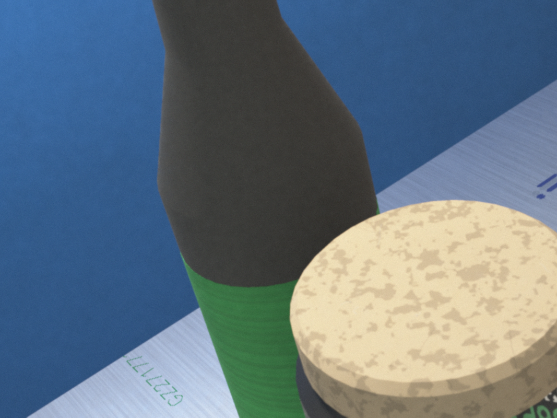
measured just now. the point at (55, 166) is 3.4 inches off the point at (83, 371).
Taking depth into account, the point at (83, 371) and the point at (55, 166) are 3.4 inches apart.
